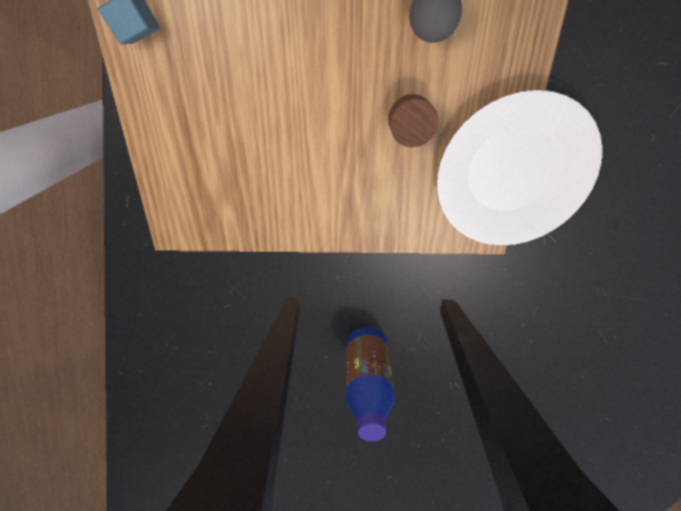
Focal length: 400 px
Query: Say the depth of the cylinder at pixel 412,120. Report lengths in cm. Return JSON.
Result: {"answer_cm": 36.7}
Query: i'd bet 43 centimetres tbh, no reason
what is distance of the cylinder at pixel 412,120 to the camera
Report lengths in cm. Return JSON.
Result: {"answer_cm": 36.7}
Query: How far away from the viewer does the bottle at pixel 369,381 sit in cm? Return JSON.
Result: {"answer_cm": 45.2}
